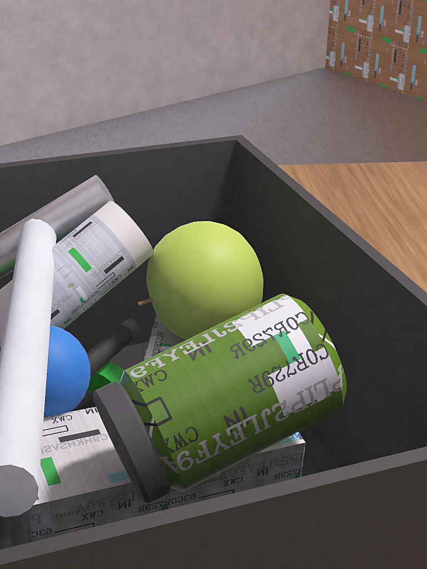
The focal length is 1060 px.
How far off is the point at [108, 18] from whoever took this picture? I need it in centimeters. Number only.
331.3
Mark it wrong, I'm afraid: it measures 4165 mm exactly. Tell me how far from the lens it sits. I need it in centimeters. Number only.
416.5
